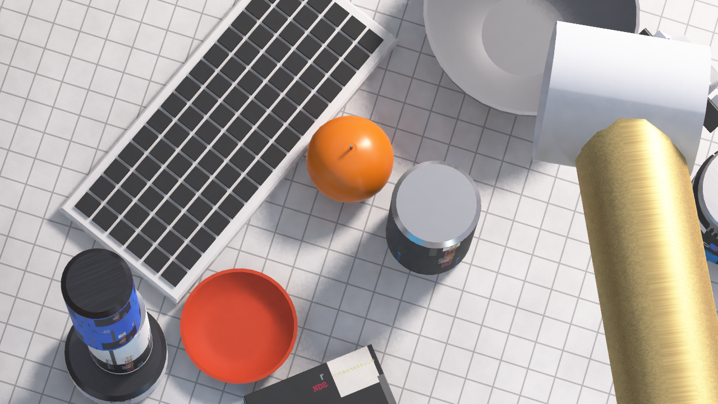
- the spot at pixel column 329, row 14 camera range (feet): 7.5
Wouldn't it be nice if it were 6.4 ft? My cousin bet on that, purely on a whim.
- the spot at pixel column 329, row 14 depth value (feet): 7.5
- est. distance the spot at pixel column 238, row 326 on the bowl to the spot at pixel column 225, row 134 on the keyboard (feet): 0.5
